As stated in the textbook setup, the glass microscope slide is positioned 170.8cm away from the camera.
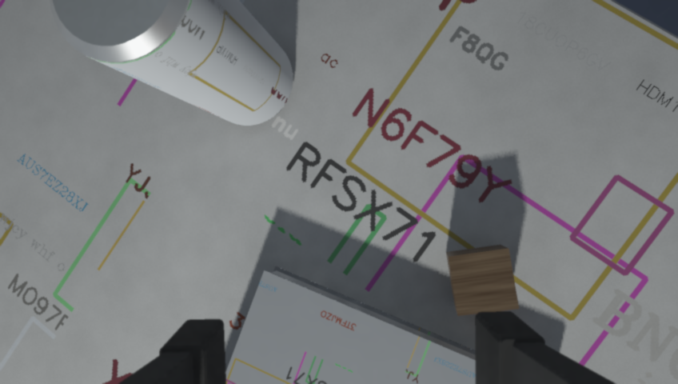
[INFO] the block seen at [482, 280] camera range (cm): 24.2
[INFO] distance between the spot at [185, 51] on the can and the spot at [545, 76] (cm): 18.8
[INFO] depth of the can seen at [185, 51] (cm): 17.8
